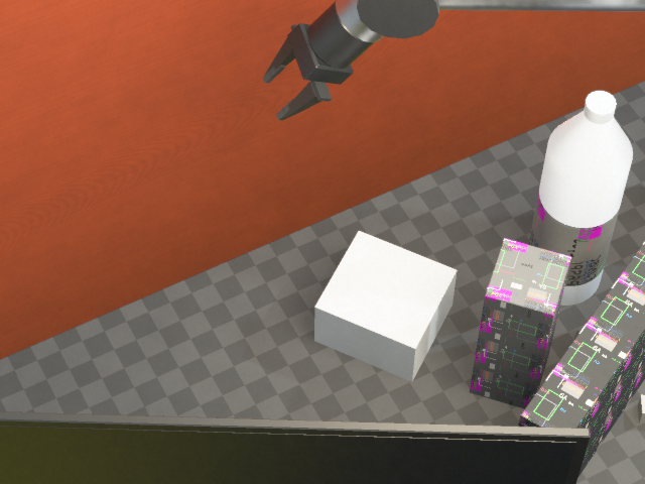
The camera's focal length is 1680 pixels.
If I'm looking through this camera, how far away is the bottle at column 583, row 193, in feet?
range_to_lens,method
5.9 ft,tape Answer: 5.9 ft
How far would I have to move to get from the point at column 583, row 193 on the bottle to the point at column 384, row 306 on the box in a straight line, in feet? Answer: ~0.9 ft
